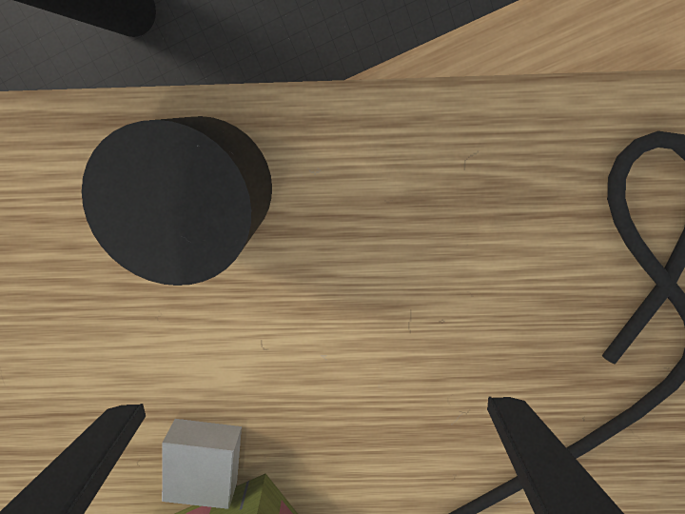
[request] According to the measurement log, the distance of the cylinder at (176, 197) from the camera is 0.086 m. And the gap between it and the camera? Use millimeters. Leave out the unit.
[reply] 86
